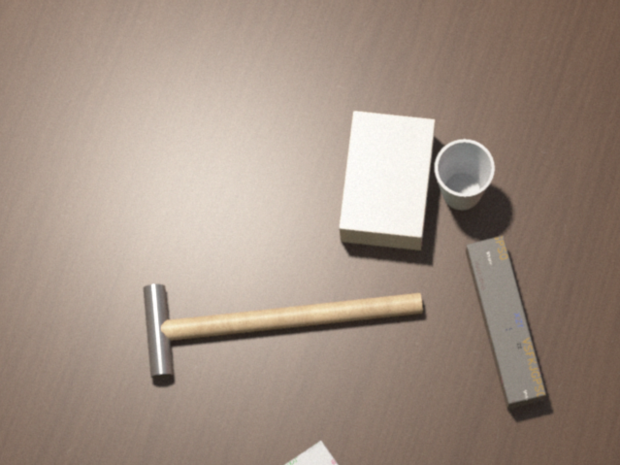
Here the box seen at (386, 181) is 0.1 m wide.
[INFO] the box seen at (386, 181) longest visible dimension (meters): 0.16
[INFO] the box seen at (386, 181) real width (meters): 0.1
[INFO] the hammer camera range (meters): 2.35
